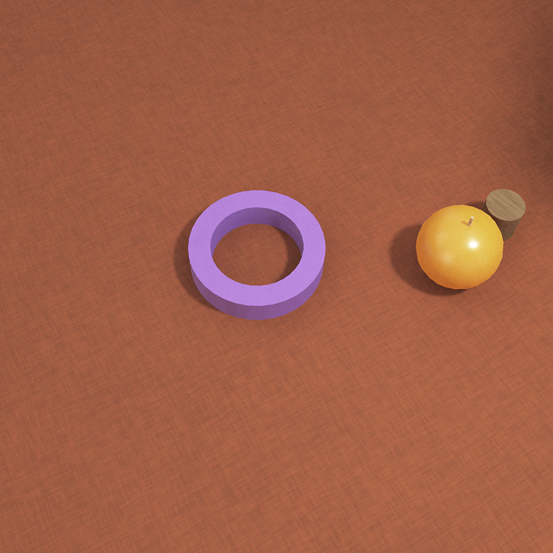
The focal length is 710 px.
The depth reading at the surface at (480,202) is 633 mm.
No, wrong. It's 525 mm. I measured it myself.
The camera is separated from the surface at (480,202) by 525 mm.
